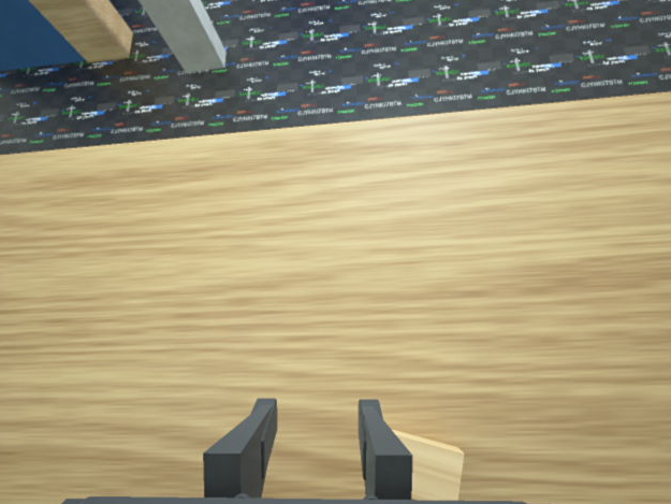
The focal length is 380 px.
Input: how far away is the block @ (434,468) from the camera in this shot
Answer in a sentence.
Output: The depth is 0.2 m.
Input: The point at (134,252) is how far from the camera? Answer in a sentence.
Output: The point at (134,252) sits about 0.27 m away.
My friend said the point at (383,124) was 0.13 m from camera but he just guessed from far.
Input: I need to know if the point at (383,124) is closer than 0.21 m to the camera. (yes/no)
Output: No
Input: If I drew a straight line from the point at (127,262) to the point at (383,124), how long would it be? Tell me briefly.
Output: Around 0.21 m, point to point.
